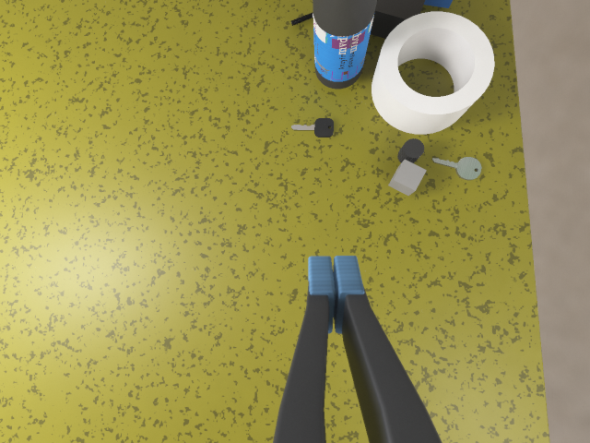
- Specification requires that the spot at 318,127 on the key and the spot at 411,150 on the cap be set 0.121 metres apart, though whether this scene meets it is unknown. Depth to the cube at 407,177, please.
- Approximately 0.314 metres.
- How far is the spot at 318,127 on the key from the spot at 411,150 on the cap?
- Approximately 0.108 metres.
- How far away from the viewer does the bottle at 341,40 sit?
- Approximately 0.28 metres.
